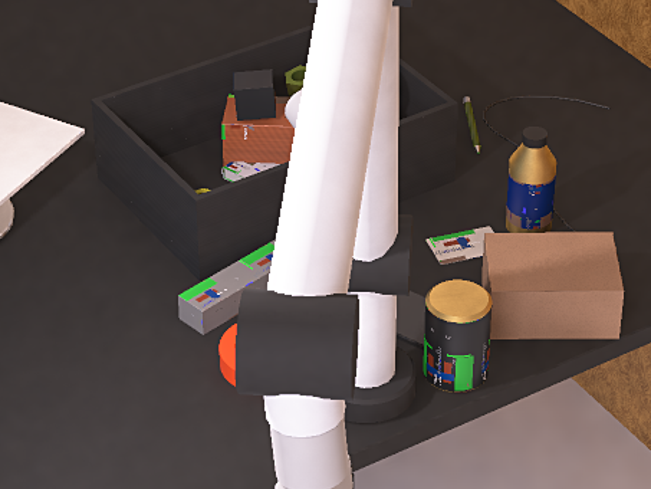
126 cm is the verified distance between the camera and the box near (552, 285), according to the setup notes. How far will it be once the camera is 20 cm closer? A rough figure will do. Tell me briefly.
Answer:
That would be 106 cm.
